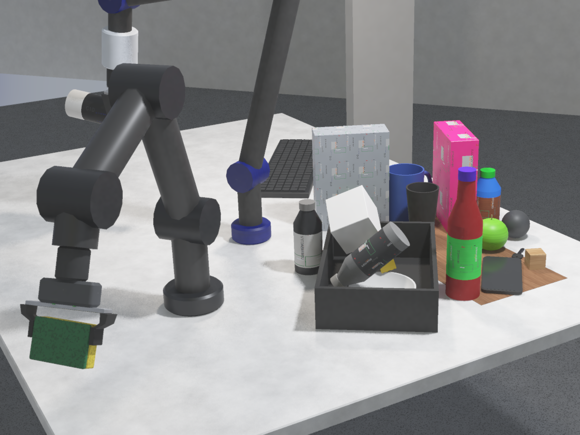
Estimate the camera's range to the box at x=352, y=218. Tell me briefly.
5.2 feet from the camera.
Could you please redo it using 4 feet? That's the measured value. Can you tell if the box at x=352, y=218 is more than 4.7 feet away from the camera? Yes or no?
No
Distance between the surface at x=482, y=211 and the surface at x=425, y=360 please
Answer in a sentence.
I get 1.4 feet.
